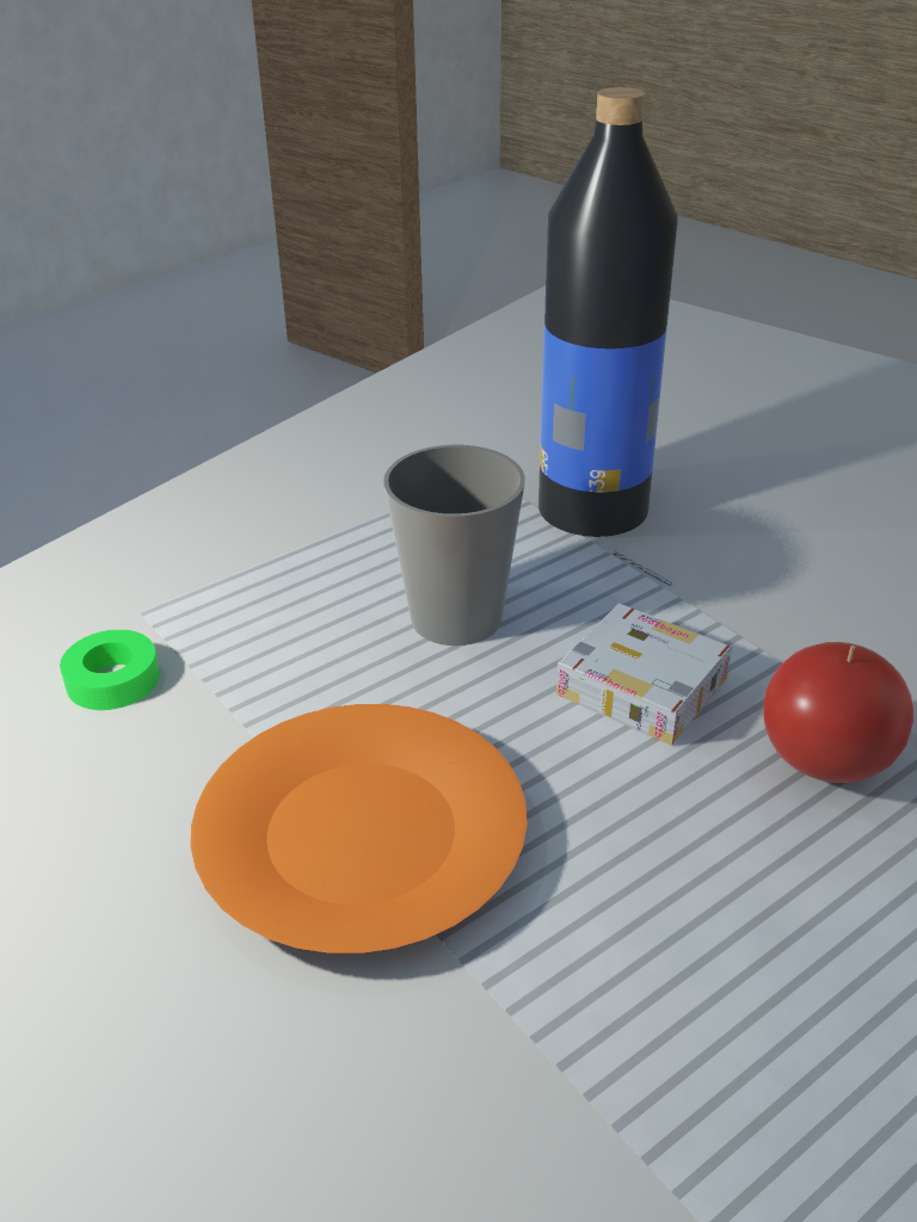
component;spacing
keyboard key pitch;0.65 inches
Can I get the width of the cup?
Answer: 3.1 inches
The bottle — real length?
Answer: 12.4 inches
